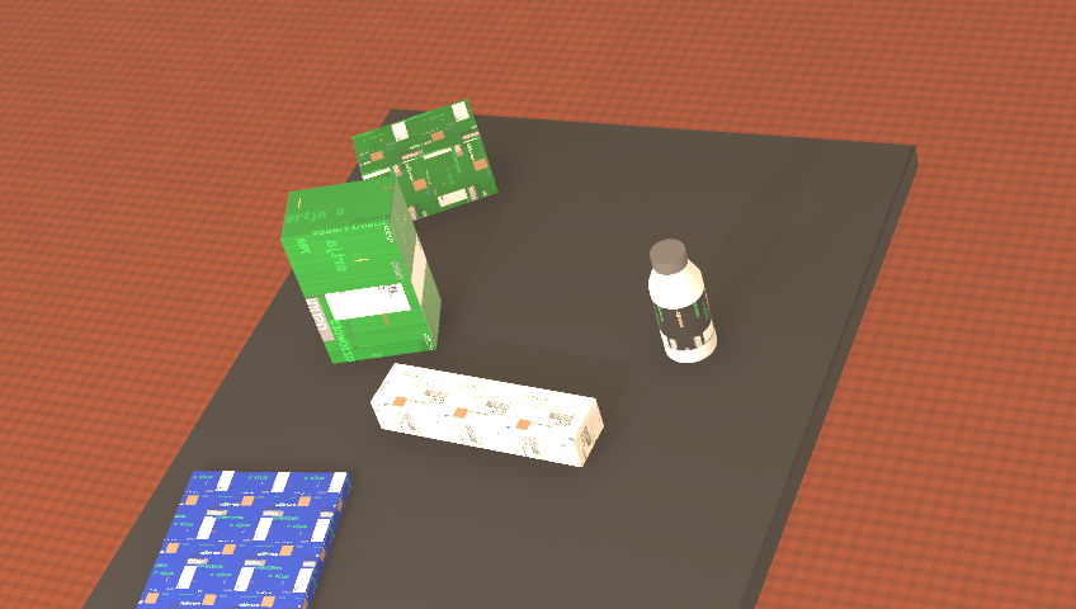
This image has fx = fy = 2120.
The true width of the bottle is 0.05 m.
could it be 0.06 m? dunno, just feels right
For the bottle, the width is 0.05 m.
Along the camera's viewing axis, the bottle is 1.76 m out.
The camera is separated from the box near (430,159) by 1.99 m.
